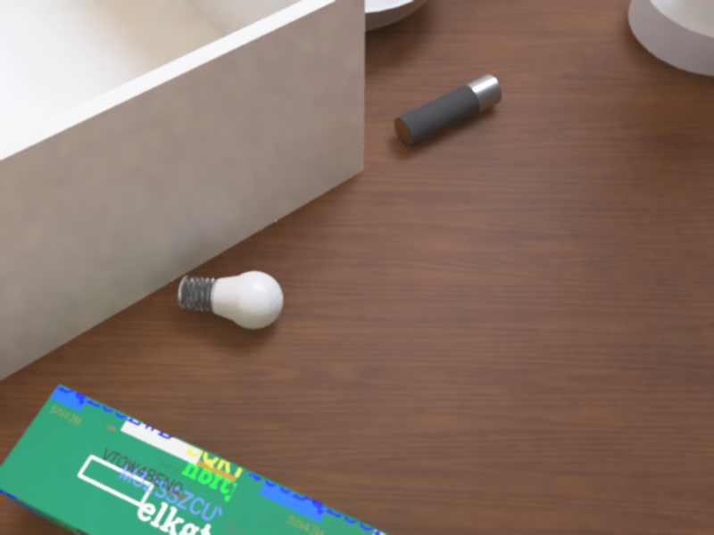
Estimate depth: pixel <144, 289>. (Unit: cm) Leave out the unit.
35.1
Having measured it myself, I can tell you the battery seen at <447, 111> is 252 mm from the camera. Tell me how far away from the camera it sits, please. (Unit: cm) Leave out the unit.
25.2
